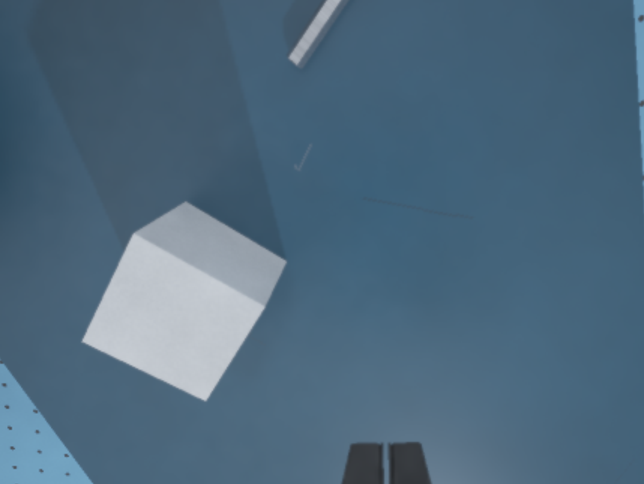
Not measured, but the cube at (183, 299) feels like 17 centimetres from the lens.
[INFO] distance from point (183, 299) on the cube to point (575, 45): 12 centimetres
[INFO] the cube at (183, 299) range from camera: 12 centimetres
